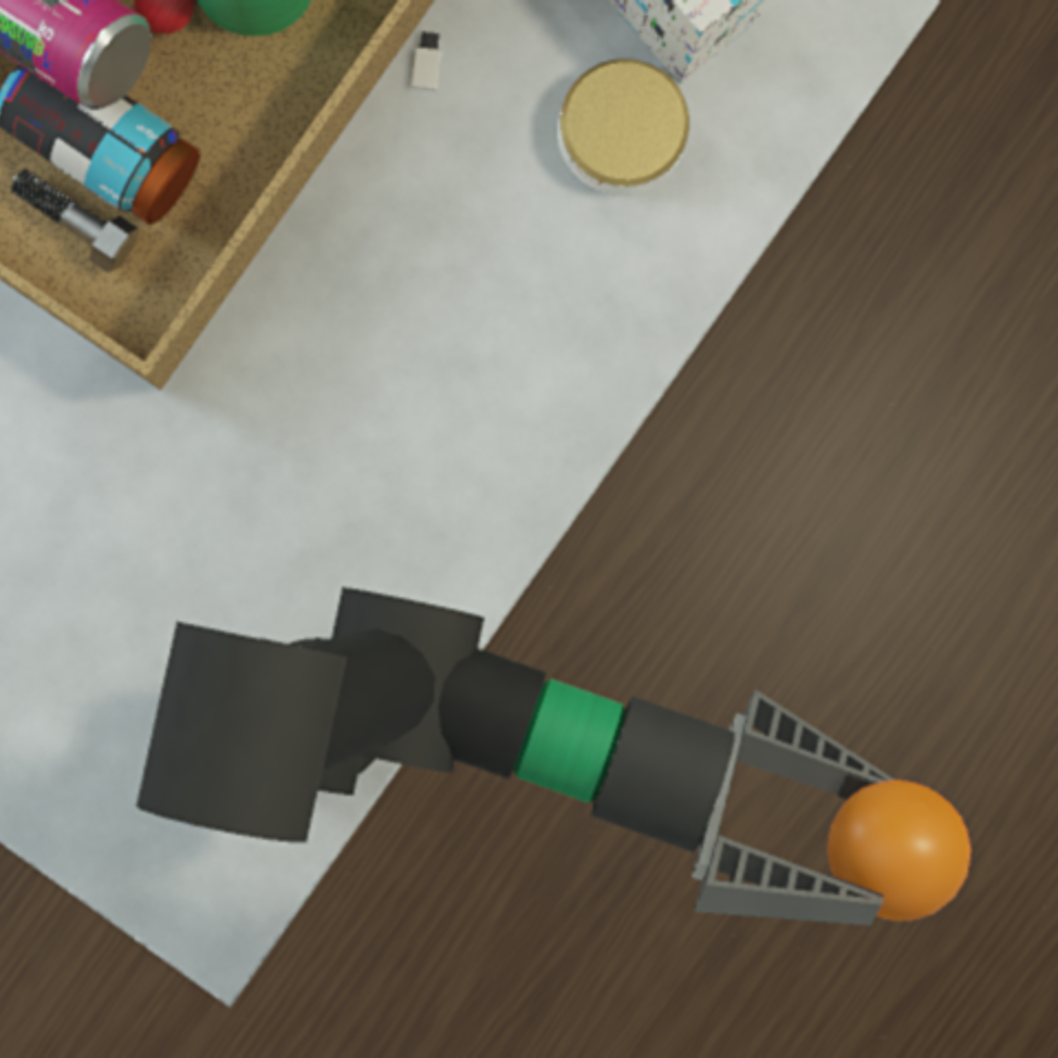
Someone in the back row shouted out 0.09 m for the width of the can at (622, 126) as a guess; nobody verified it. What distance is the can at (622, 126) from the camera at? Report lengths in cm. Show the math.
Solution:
True size ≈ 8.3 cm
Edge pixels: (565, 97), (679, 154)
Size in the image = sqrt((679 - 565)^2 + (154 - 97)^2) = 127 px
Focal length ≈ 2300 px
Distance from the camera = focal length * true size / size in the image = 2300 * 8.3 / 127 = 150.3 cm
